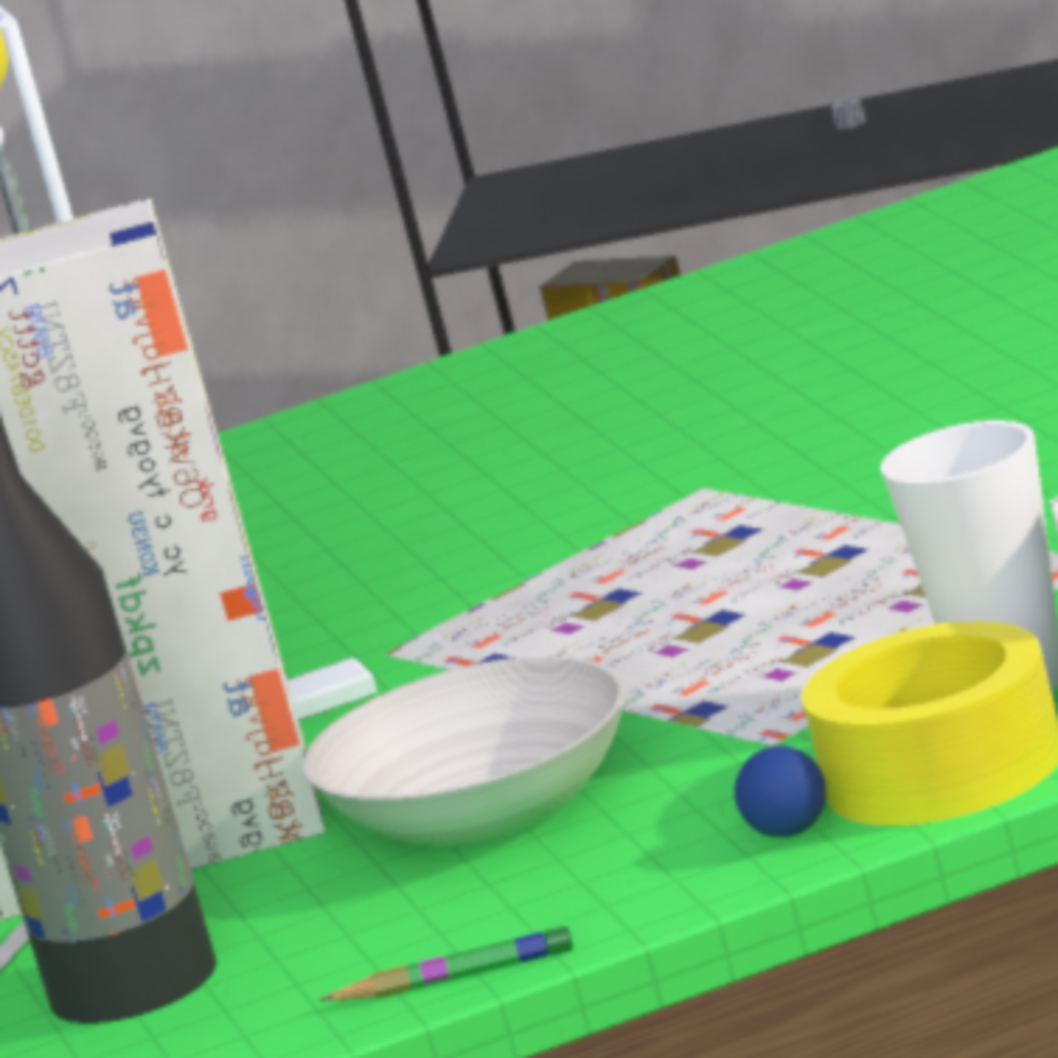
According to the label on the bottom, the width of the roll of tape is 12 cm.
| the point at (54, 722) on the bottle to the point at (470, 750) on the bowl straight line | 31 cm |
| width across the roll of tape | 12 cm |
